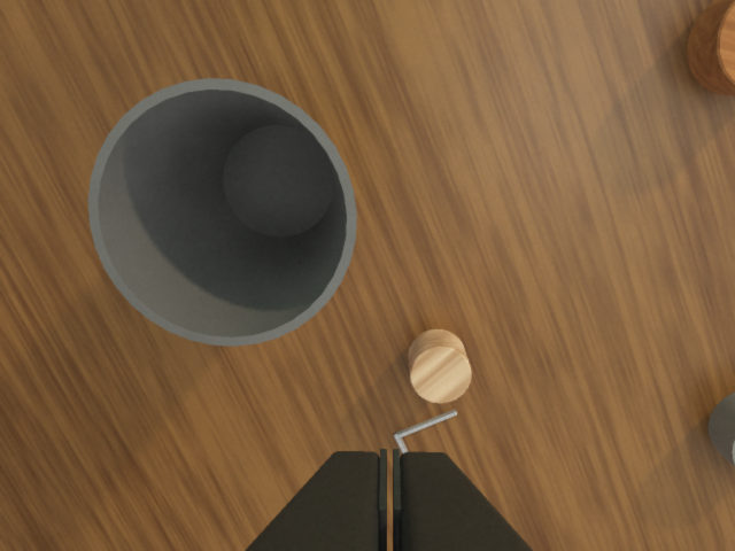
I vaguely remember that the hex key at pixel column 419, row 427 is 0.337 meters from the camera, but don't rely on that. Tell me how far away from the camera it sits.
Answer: 0.318 meters.
